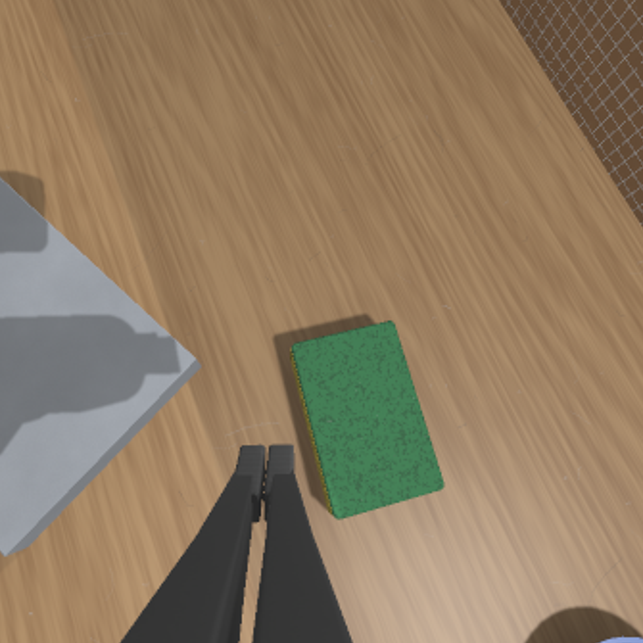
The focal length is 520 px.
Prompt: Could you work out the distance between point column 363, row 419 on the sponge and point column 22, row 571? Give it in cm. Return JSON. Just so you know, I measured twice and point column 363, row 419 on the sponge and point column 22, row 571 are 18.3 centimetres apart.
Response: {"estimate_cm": 18.3}

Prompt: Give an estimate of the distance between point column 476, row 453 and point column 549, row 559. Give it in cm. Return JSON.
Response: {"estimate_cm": 6.3}

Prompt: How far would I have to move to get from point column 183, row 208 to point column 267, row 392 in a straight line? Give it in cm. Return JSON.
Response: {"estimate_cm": 12.3}

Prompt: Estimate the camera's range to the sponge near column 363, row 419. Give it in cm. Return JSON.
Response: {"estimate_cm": 26.8}

